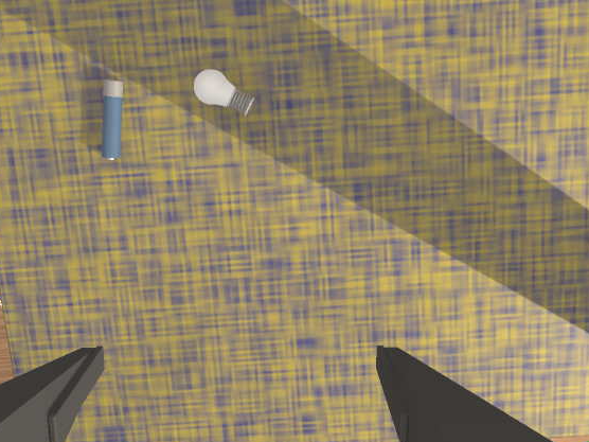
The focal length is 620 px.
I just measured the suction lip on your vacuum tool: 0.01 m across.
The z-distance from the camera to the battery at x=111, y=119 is 0.353 m.
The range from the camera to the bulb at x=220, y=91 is 0.344 m.
